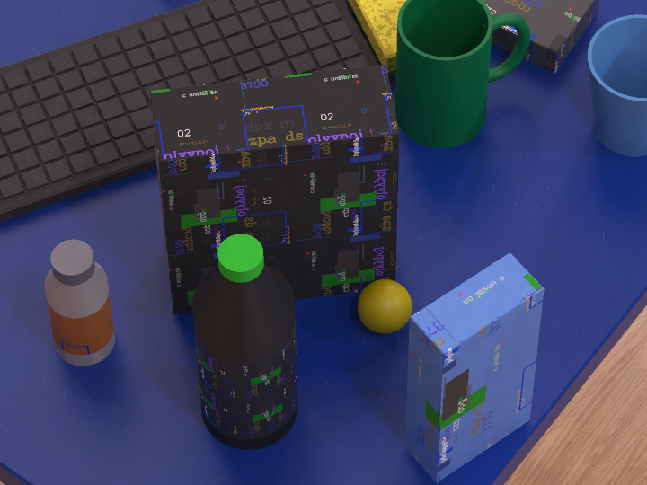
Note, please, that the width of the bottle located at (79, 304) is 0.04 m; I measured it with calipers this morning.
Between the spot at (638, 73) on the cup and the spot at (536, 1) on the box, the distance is 0.1 m.
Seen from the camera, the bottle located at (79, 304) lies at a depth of 1.78 m.
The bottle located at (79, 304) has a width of 0.04 m.
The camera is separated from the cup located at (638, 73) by 1.97 m.
